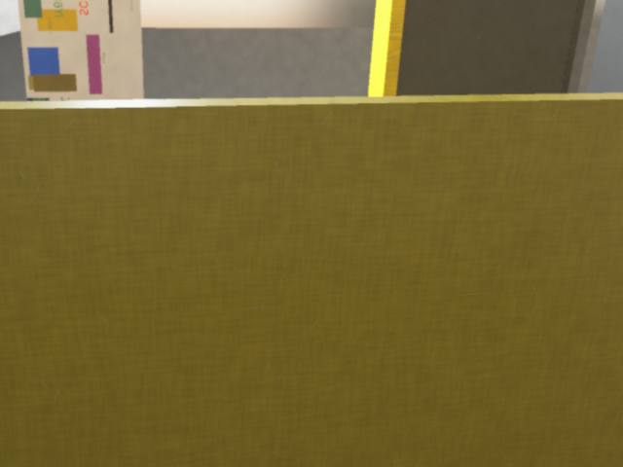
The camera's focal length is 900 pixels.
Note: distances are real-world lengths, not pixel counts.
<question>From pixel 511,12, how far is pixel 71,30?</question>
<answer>175 cm.</answer>
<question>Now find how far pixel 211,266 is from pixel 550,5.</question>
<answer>64 cm.</answer>
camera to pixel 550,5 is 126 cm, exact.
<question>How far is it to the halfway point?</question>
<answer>63 cm.</answer>
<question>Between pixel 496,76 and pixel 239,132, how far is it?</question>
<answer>58 cm.</answer>
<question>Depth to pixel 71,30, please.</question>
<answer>269 cm.</answer>
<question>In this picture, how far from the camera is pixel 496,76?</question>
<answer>133 cm.</answer>
